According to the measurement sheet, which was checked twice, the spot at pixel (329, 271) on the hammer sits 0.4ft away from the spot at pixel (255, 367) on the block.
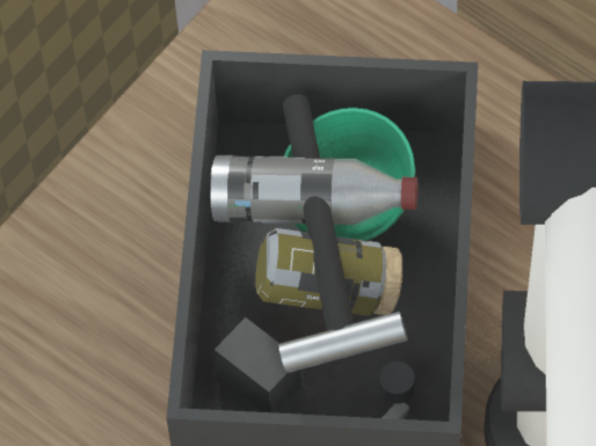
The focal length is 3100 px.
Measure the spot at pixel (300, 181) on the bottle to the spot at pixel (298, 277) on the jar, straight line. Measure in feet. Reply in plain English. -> The Euclidean distance from the spot at pixel (300, 181) on the bottle to the spot at pixel (298, 277) on the jar measures 0.3ft.
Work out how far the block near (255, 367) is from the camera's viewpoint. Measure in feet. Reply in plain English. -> Along the camera's viewing axis, the block near (255, 367) is 8.9ft out.
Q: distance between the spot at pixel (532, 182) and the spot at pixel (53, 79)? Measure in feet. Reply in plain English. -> Between the spot at pixel (532, 182) and the spot at pixel (53, 79), the distance is 3.9ft.
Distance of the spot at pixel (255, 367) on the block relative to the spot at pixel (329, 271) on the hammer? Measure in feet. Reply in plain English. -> Taking depth into account, the spot at pixel (329, 271) on the hammer and the spot at pixel (255, 367) on the block are 0.4ft apart.
